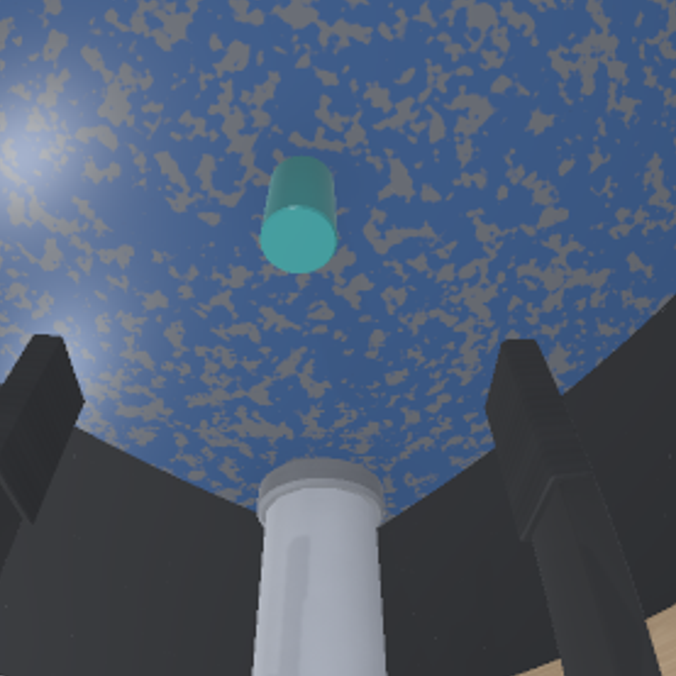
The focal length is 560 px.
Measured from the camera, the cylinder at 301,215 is 0.197 metres away.
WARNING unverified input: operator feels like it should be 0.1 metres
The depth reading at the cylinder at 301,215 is 0.197 metres.
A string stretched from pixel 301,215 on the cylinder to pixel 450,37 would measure 0.101 metres.
